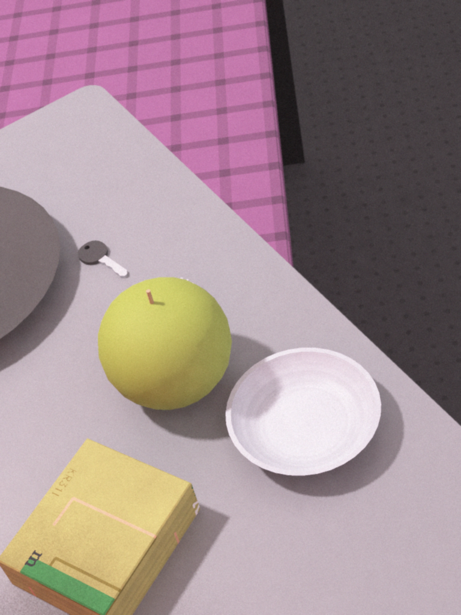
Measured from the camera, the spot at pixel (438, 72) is 230.9cm away.
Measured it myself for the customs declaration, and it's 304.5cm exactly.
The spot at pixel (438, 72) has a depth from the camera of 304.5cm.
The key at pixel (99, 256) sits 98.1cm from the camera.
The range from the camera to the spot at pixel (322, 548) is 75.6cm.
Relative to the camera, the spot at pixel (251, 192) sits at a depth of 101.3cm.
